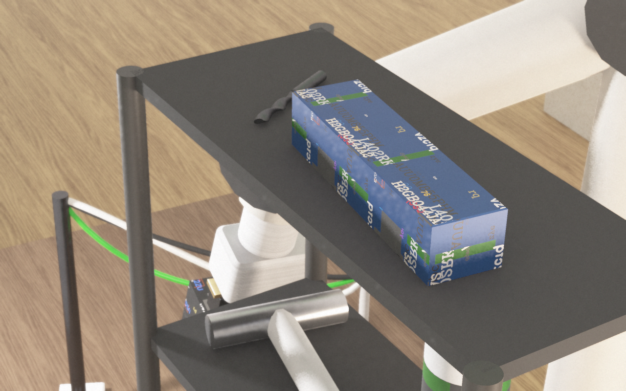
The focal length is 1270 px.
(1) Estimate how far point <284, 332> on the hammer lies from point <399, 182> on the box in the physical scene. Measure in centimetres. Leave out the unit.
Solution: 30.9
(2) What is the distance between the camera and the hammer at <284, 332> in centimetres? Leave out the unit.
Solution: 96.5
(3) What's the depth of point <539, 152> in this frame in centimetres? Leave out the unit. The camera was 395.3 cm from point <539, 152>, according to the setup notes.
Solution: 395.3
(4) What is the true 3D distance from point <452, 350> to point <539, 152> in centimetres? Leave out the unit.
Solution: 339.8
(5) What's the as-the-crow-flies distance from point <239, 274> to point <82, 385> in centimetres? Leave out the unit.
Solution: 50.3
